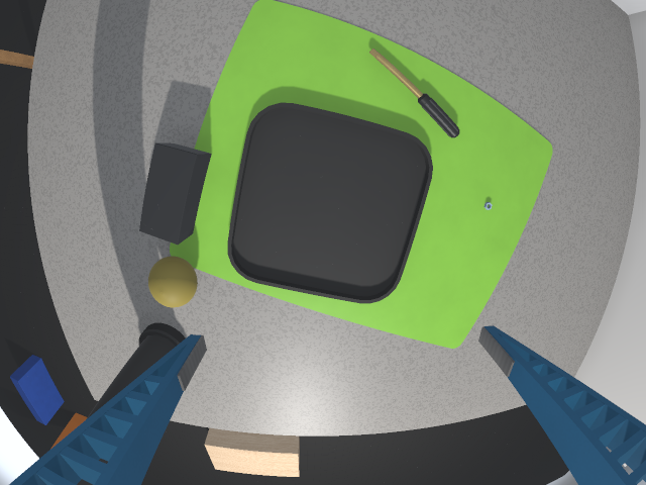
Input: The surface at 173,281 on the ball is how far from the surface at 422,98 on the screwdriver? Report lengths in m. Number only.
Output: 0.367
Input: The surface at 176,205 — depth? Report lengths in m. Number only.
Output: 0.297
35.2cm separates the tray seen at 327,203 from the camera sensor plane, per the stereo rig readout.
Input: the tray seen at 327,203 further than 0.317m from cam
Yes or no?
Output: Yes
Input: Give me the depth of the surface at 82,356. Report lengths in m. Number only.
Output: 0.424
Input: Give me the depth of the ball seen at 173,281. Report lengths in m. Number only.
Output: 0.314
